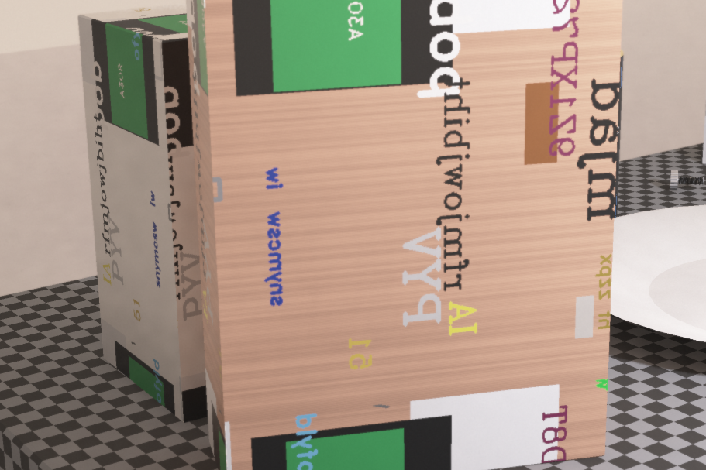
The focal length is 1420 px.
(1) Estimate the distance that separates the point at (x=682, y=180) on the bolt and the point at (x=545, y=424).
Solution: About 44 centimetres, straight-line.
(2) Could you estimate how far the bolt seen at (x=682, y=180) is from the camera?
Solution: It's 99 centimetres away.
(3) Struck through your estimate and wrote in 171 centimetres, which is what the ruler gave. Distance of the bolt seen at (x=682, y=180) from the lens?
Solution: That's 171 centimetres.
